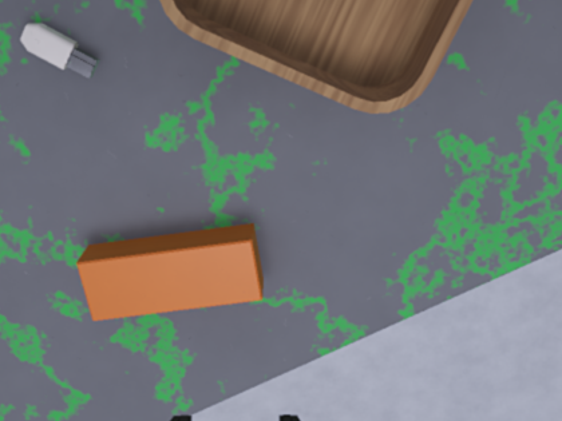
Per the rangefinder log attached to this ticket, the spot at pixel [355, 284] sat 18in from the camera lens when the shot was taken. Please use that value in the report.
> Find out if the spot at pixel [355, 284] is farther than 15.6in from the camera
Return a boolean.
true
